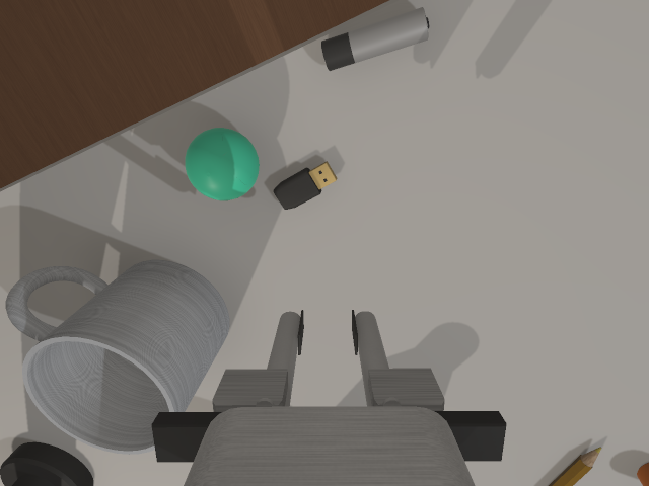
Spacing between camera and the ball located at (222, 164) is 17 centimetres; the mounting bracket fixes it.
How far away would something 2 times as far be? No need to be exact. 34 centimetres
